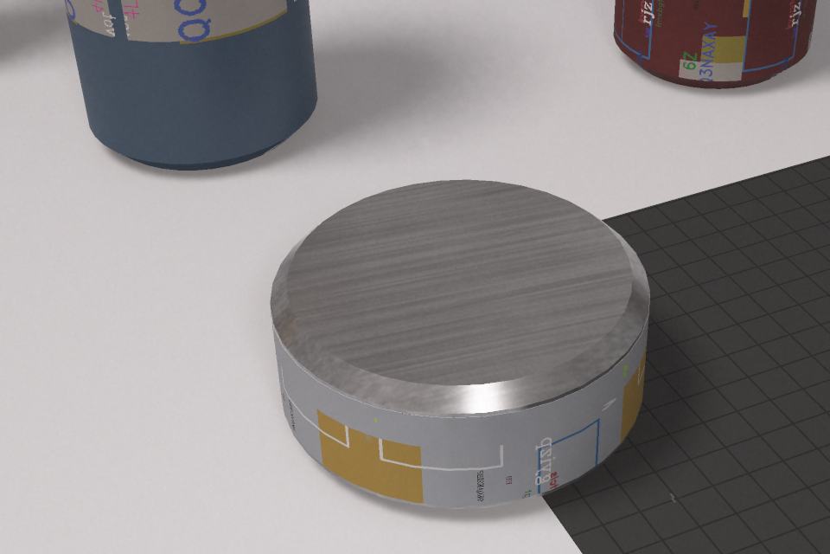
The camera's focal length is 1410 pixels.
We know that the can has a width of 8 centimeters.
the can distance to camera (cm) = 29
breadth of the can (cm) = 8
